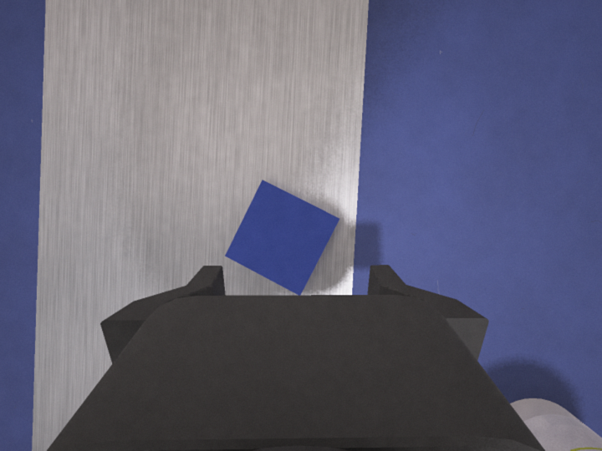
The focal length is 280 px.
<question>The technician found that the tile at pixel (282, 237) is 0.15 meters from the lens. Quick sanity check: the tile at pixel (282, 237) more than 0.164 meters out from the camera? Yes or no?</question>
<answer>No.</answer>
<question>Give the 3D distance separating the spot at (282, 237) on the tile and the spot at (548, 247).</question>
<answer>0.138 meters.</answer>
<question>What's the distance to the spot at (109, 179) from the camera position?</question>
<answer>0.167 meters.</answer>
